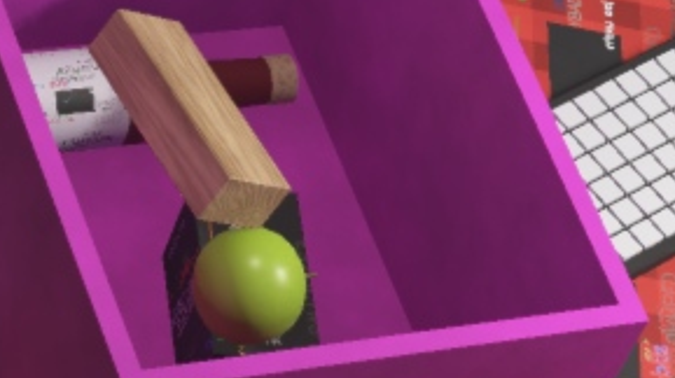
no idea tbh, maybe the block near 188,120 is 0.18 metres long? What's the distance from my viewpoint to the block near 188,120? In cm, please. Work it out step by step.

True size ≈ 14.7 cm
Endpoints: (115, 11), (258, 225)
Apparent size = sqrt((258 - 115)^2 + (225 - 11)^2) = 257 px
Focal length ≈ 3720 px
Distance from the camera = focal length * true size / apparent size = 3720 * 14.7 / 257 = 212.8 cm
